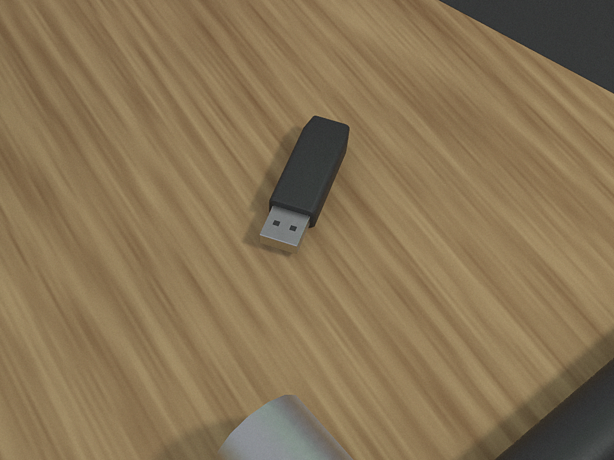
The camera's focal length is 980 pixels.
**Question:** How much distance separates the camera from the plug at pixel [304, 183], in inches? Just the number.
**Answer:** 11.8

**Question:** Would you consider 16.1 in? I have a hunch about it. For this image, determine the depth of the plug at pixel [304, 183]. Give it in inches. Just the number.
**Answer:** 11.8

